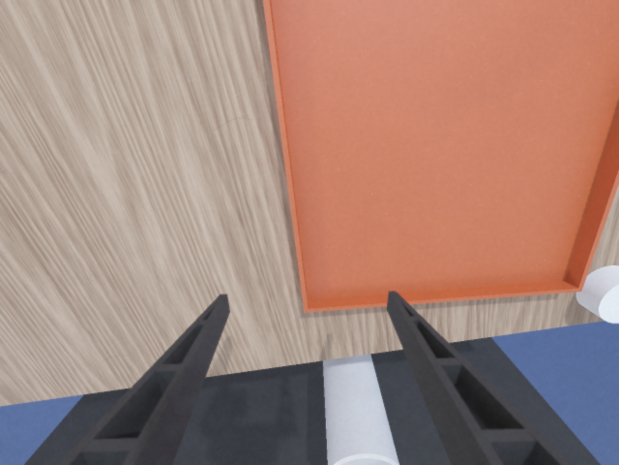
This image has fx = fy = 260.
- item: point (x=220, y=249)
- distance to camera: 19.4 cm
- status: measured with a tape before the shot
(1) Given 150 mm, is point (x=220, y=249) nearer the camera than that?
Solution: no
